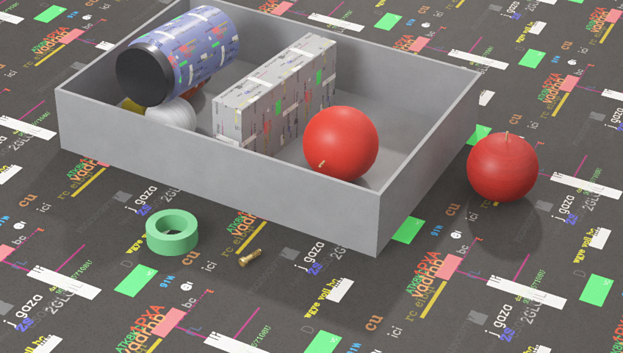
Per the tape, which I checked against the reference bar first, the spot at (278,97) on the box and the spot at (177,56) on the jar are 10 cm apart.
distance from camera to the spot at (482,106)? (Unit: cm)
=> That's 125.7 cm.
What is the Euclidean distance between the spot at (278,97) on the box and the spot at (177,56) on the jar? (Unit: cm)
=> 10 cm
